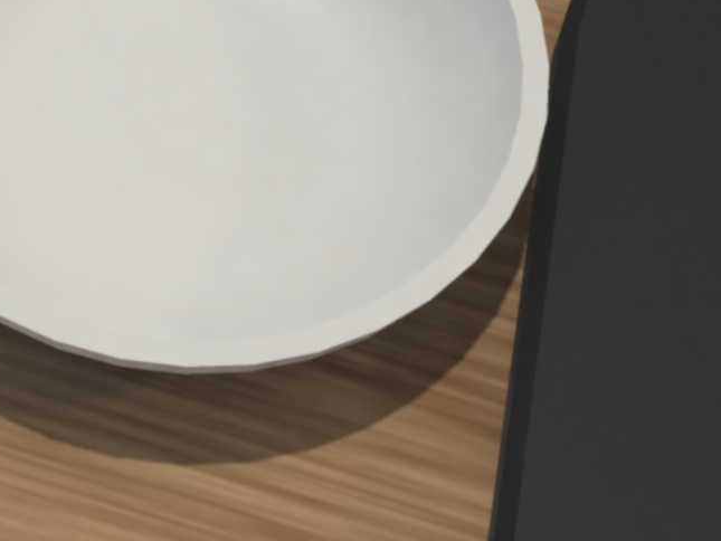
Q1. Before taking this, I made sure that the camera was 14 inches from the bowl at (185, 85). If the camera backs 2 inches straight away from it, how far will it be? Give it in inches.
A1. It works out to 16 inches.

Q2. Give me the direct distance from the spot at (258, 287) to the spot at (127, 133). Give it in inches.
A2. Straight line: 1 inch.

